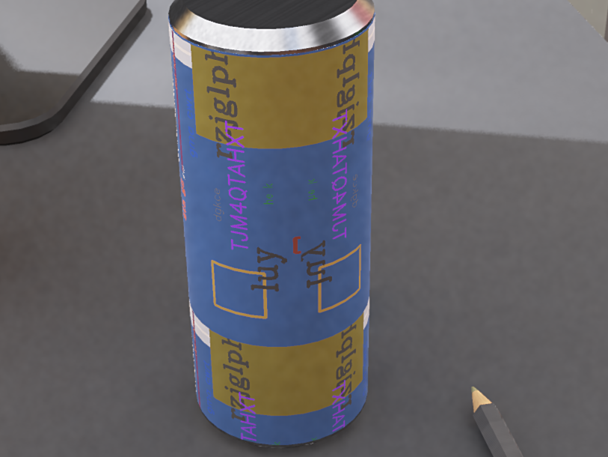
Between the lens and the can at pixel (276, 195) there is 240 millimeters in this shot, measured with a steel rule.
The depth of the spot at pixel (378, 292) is 327 millimeters.
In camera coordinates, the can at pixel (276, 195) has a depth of 240 millimeters.
